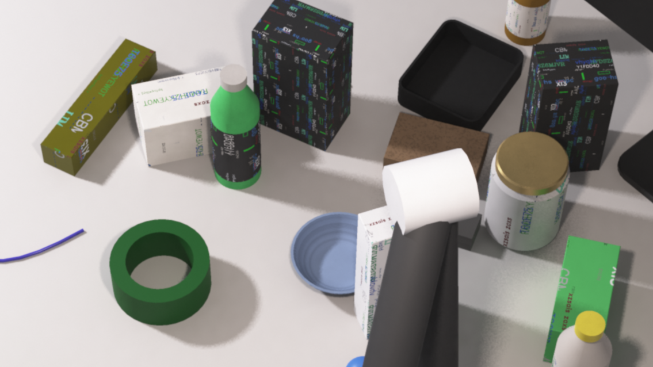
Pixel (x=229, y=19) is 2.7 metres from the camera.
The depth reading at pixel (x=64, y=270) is 2.43 metres.
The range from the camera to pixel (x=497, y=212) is 2.41 metres.
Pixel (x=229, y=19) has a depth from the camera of 2.7 metres.
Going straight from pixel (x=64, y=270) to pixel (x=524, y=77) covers 0.74 metres.
